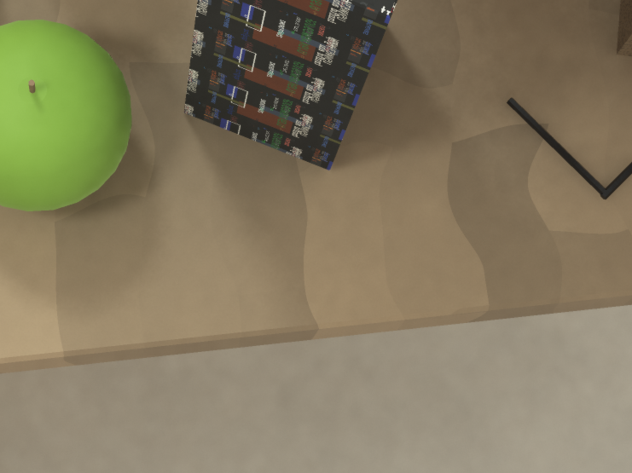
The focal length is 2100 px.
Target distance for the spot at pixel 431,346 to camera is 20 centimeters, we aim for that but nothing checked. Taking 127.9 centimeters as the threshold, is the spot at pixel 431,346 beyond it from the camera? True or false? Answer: true
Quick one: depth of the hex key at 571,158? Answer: 93.9 centimeters
